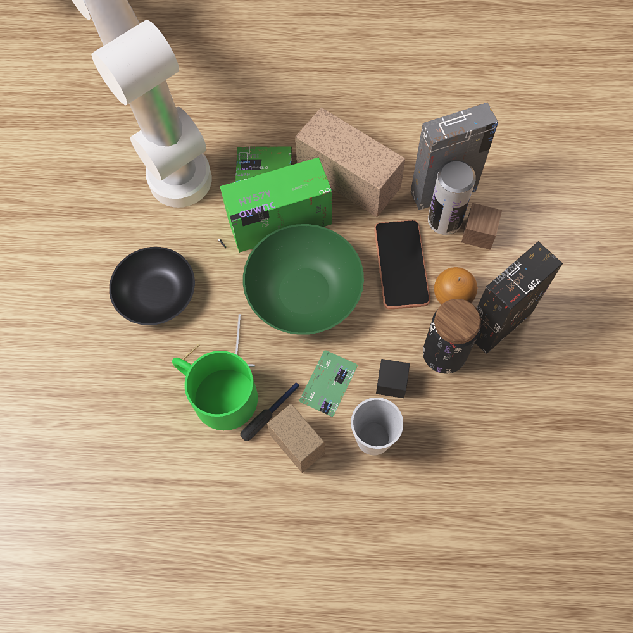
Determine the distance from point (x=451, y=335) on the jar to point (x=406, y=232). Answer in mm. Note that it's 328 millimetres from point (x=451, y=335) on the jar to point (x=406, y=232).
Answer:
328 millimetres, as you mentioned.
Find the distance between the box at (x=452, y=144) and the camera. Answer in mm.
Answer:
1427 millimetres from the camera.
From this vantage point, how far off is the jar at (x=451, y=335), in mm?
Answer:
That's 1332 millimetres.
